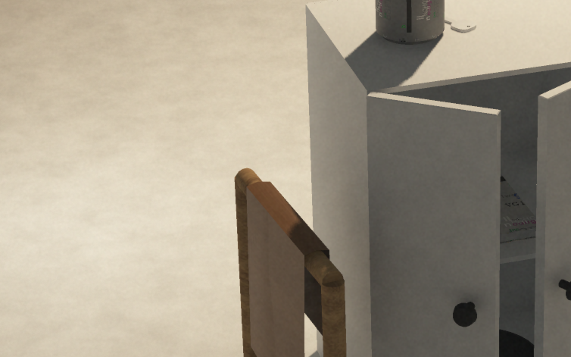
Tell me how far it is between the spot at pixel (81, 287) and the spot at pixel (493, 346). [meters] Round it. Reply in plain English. Straight line: 0.8 m.
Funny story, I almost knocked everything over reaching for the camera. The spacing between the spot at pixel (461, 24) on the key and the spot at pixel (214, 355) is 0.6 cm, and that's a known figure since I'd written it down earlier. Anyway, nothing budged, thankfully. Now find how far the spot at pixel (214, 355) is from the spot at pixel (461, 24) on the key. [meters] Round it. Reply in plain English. That 0.6 cm doesn't fit this picture. I'd estimate 0.6 m.
